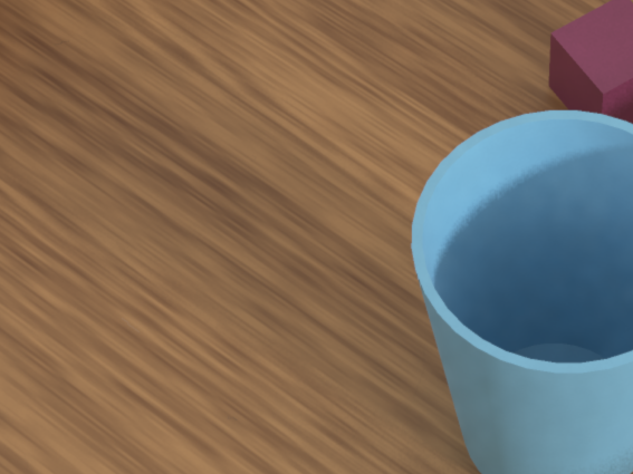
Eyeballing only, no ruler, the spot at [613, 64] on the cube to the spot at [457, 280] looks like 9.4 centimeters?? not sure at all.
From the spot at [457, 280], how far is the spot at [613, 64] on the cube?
About 12.1 centimeters apart.
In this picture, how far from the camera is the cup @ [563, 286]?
Maybe 65.2 centimeters.
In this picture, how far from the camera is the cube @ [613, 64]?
Its depth is about 70.1 centimeters.
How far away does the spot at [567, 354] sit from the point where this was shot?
Around 67.4 centimeters.
